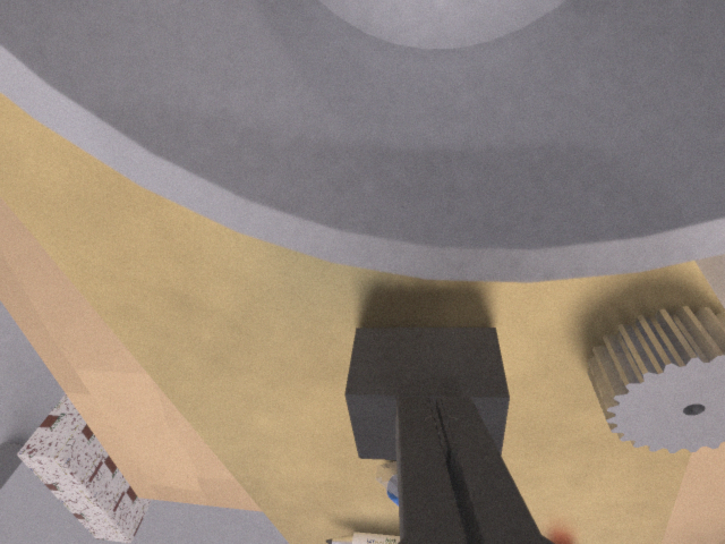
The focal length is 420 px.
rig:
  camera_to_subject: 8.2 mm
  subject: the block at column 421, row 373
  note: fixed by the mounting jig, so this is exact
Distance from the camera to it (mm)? About 132 mm, going by the photo. Is 8.2 mm a typo?
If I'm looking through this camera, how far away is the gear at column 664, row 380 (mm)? 124 mm
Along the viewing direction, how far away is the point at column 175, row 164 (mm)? 29 mm
